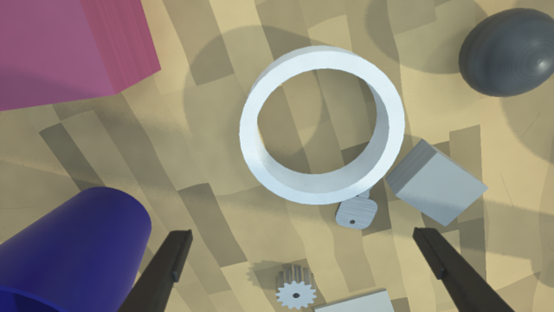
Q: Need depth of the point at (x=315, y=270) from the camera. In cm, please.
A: 25.1cm or so.
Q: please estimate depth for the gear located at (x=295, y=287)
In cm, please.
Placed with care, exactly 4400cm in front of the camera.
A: It looks closer to 23.7cm, so I'd double-check that 4400cm.
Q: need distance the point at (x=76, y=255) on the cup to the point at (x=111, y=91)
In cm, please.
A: They're about 8.8cm apart.
